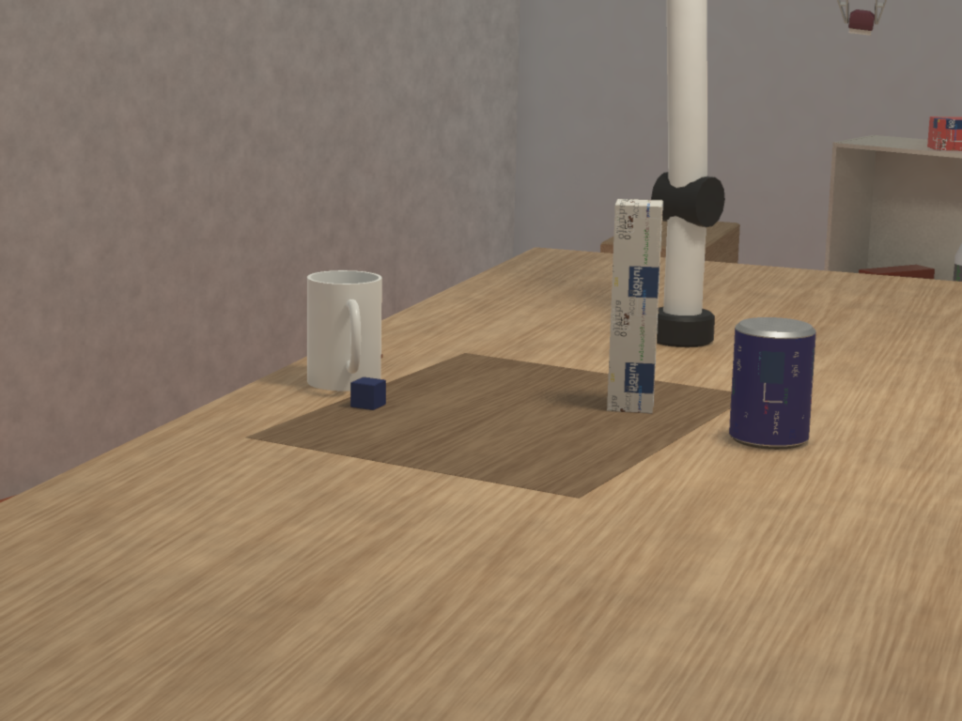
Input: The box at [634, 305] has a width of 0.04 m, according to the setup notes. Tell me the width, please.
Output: 0.04 m
